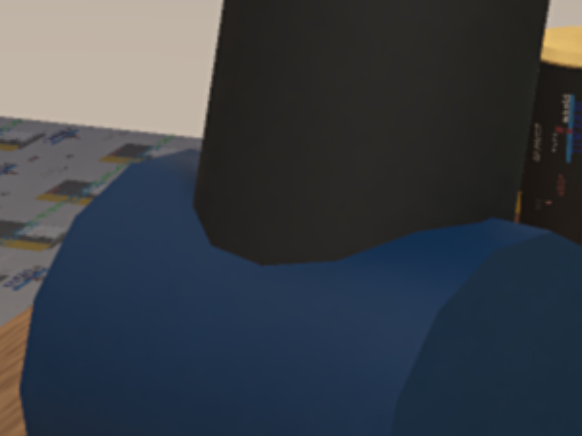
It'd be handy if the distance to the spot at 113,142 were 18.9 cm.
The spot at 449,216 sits 61.6 cm from the camera.
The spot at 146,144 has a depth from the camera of 550.8 cm.
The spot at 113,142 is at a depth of 551.4 cm.
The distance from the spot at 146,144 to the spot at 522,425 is 489.9 cm.
